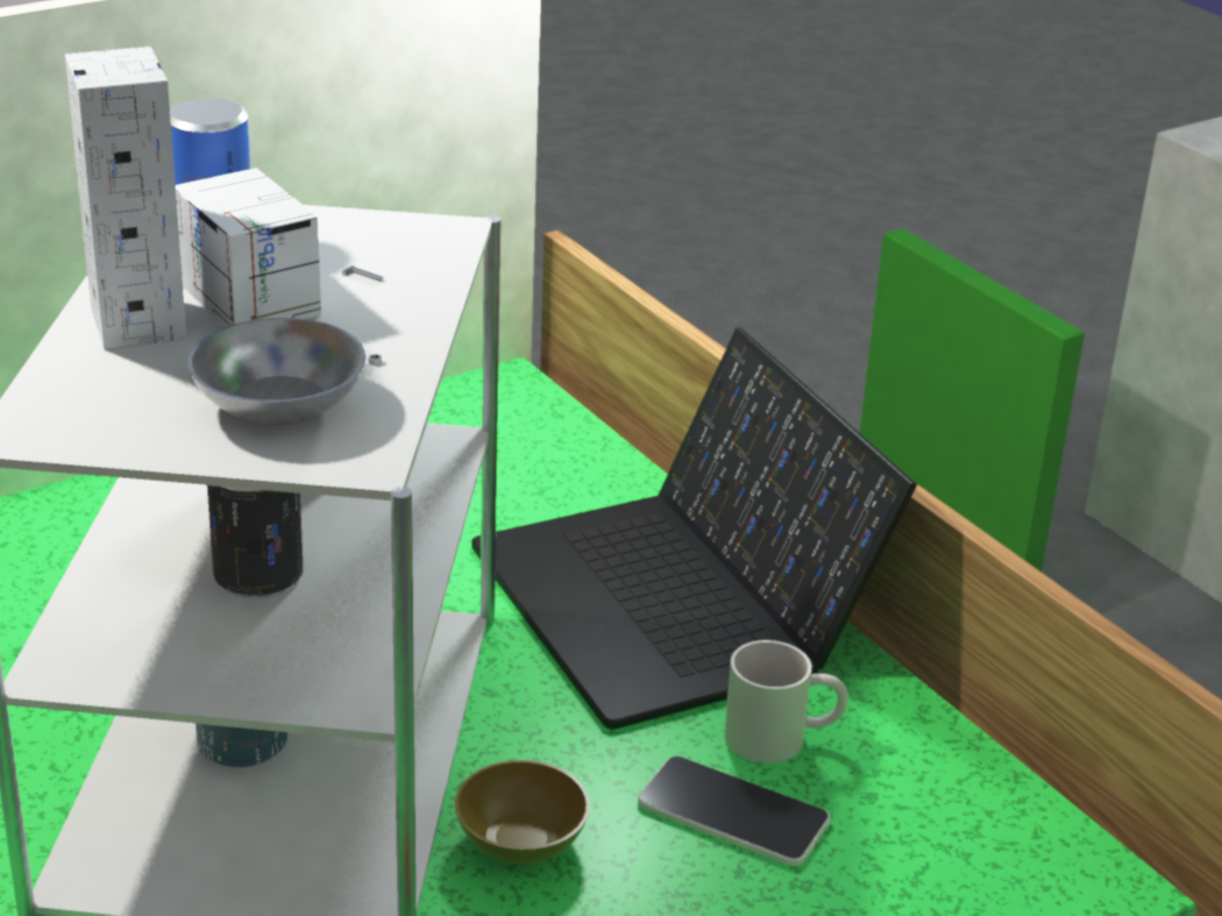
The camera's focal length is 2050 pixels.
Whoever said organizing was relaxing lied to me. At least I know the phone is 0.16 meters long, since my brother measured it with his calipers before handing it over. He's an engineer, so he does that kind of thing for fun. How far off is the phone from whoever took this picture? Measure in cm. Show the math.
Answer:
Physical span ≈ 16.0 cm (as stated)
Edges: (652, 779), (816, 841)
Apparent span = √((816 − 652)² + (841 − 779)²) = 175 px
Distance from the camera = focal length × physical span ÷ apparent span = 2050 × 16.0 ÷ 175 = 187.4 cm
